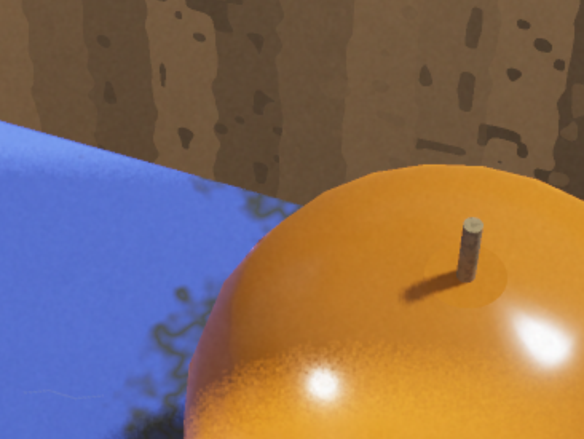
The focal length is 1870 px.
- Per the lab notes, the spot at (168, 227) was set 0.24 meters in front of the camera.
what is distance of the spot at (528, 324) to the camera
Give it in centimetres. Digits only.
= 17
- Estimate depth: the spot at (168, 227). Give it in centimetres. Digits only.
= 24
